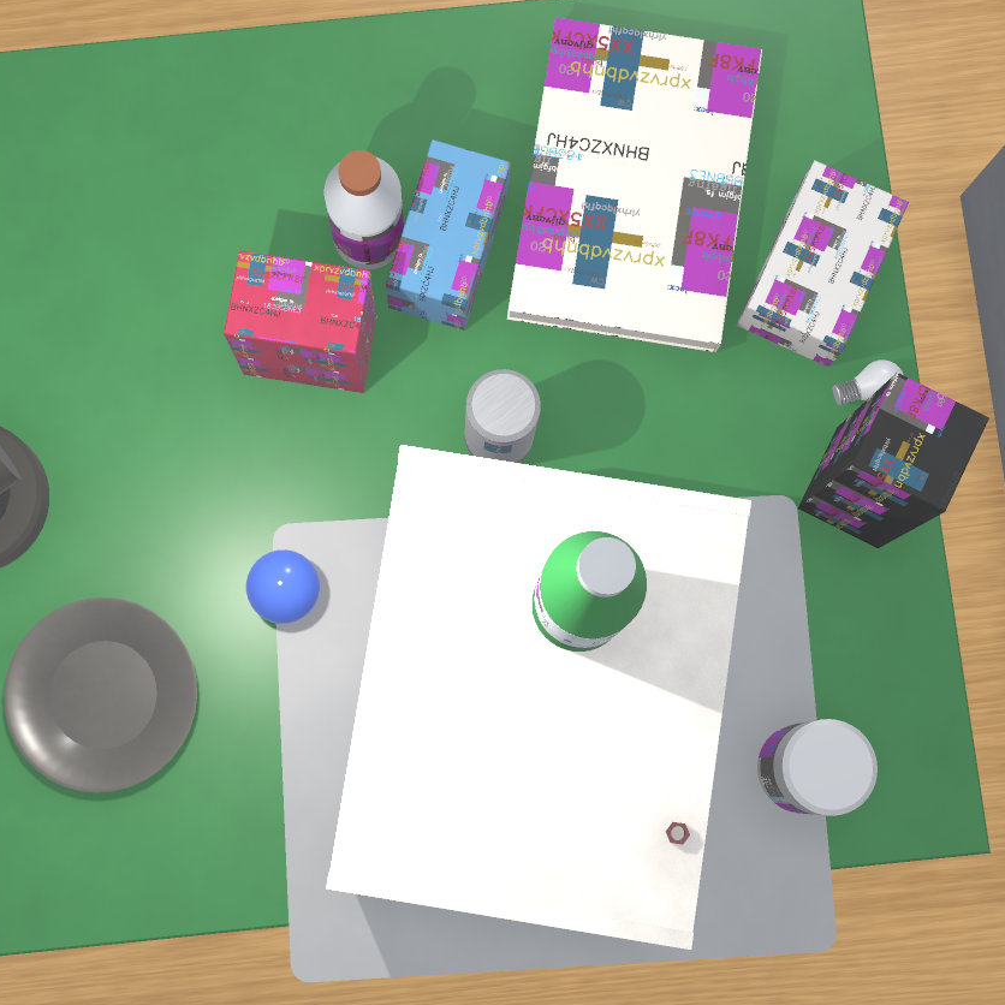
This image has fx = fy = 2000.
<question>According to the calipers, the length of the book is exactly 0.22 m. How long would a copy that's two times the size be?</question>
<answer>0.44 m</answer>
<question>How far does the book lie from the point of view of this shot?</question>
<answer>~1.41 m</answer>
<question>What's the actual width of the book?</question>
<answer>~0.15 m</answer>
